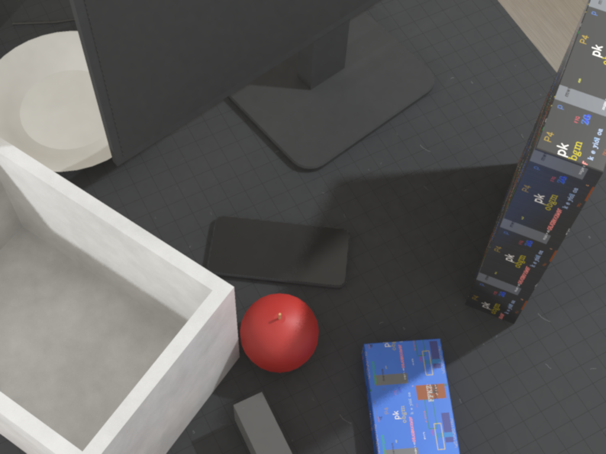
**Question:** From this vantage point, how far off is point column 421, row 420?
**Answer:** Approximately 35.7 inches

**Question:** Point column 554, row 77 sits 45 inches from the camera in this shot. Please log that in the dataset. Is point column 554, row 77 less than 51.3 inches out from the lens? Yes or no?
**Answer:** Yes

